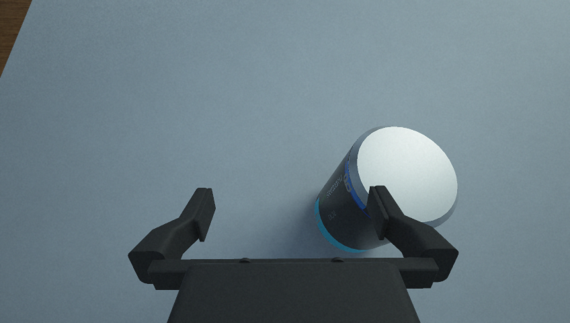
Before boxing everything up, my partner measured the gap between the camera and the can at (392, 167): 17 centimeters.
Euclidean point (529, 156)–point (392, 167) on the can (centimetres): 29
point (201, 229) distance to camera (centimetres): 13
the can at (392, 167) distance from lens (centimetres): 17
